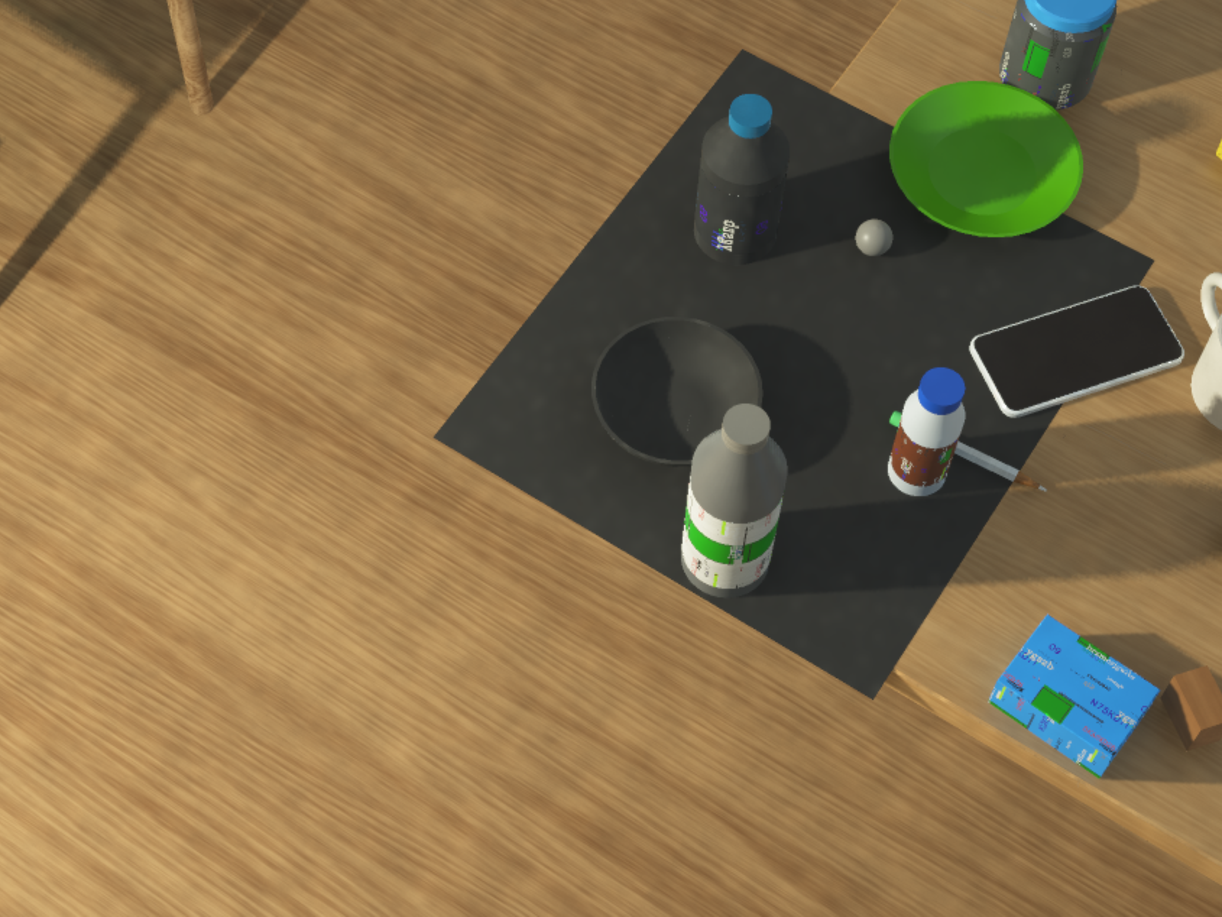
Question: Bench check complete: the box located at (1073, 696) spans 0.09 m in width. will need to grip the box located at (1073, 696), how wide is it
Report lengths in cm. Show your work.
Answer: Actual size: about 9.0 cm (your figure)
There's nothing to calculate: the width is 9.0 cm.
